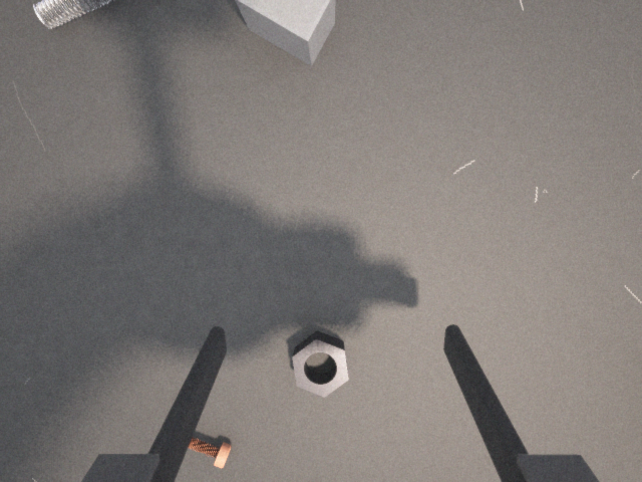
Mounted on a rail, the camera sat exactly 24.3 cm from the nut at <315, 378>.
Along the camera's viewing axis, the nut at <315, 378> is 24.3 cm out.
